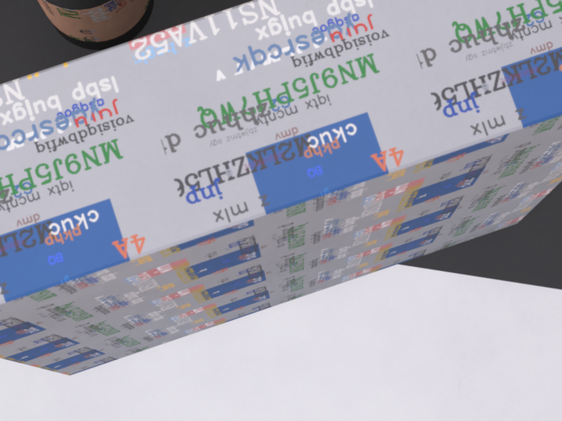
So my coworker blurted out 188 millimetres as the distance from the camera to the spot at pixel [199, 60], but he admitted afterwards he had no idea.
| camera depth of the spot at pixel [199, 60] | 387 millimetres |
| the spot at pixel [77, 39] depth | 651 millimetres |
